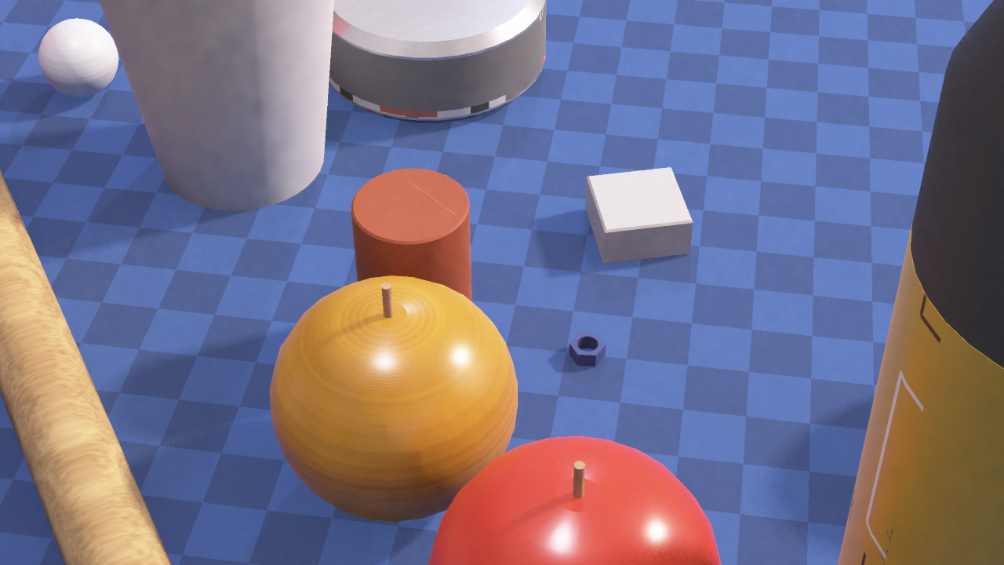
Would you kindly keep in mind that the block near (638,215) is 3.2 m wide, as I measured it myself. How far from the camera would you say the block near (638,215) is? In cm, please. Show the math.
3.2 m can't be right, so I'll go by the picture.
Actual span ~ 3.2 cm
Edge pixels: (590, 220), (687, 209)
Span in pixels = sqrt((687 - 590)**2 + (220 - 209)**2) = 98 px
Focal length ~ 1600 px
Depth = focal length * actual span / span in pixels = 1600 * 3.2 / 98 = 52.2 cm
